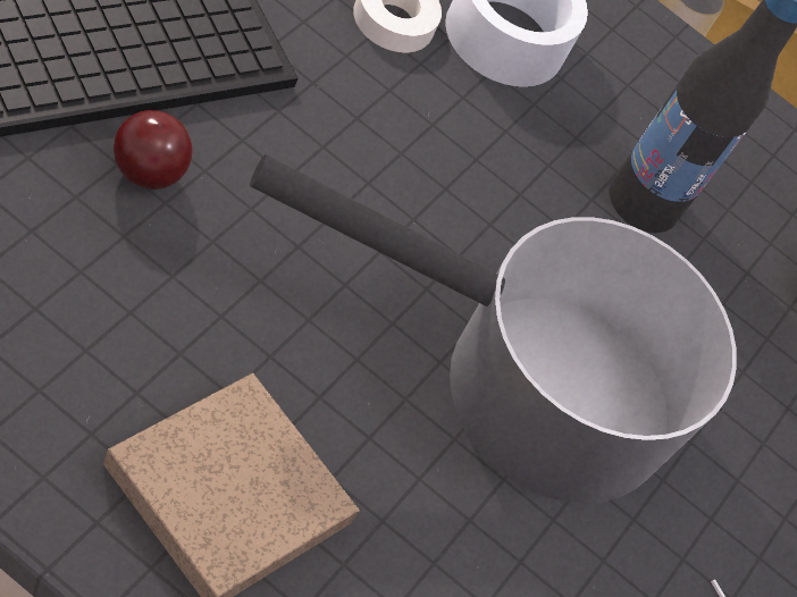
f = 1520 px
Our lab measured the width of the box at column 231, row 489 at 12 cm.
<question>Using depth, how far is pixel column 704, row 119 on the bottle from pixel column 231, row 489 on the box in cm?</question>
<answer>45</answer>
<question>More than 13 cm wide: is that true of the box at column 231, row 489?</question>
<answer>No</answer>
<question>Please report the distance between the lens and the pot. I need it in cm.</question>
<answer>114.9</answer>
